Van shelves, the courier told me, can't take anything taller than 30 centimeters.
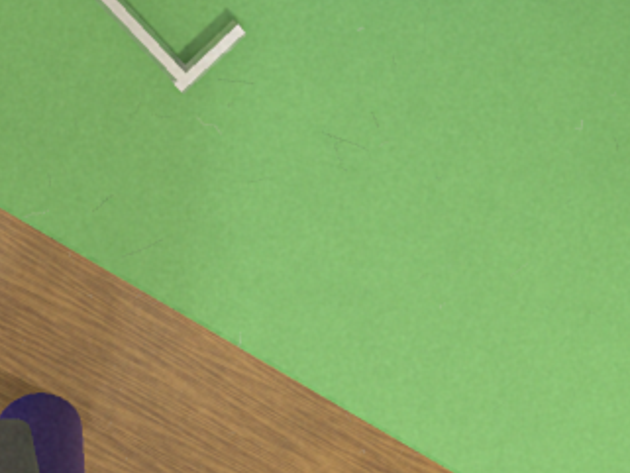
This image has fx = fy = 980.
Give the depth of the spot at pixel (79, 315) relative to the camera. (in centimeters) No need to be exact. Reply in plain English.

It's roughly 101 centimeters from the lens.

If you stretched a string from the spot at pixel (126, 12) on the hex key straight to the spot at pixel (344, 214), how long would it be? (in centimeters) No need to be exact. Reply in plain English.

That's roughly 10 centimeters.

